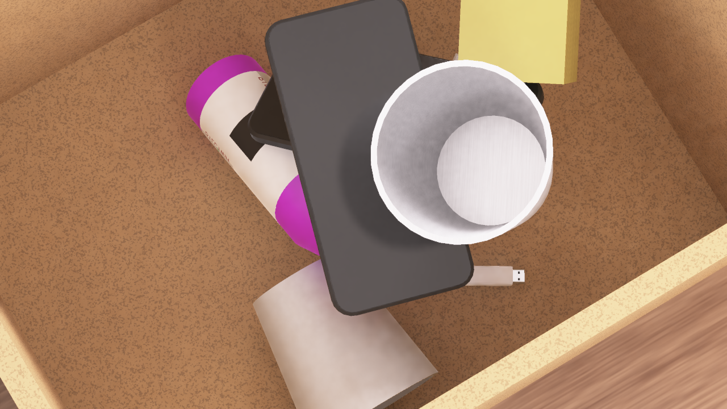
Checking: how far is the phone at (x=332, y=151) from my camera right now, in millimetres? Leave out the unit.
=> 1212
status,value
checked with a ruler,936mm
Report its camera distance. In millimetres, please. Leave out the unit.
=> 936
